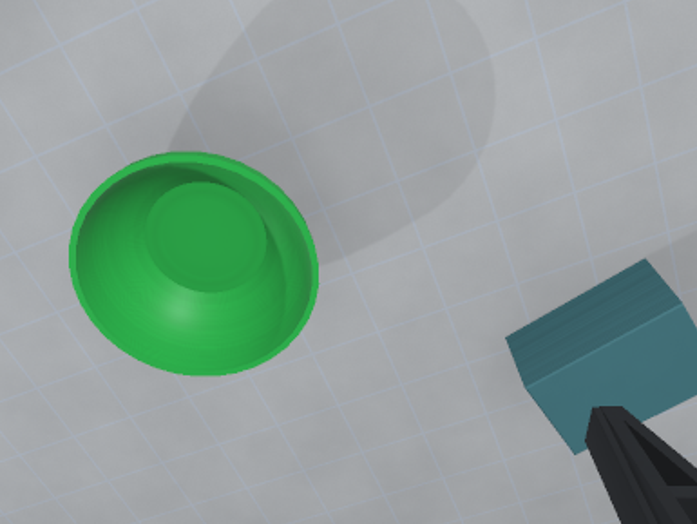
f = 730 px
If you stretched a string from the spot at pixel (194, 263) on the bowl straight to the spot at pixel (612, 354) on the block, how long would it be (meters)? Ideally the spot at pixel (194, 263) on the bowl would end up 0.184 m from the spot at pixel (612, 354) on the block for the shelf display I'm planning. 0.201 m.
